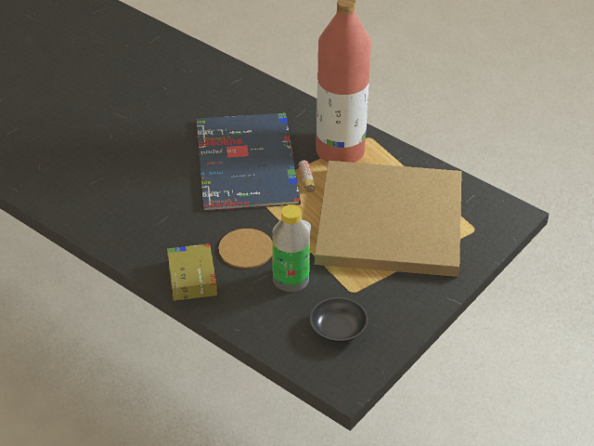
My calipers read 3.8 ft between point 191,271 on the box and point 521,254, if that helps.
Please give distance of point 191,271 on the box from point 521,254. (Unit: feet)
3.8 ft.
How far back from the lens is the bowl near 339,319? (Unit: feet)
6.3 ft.
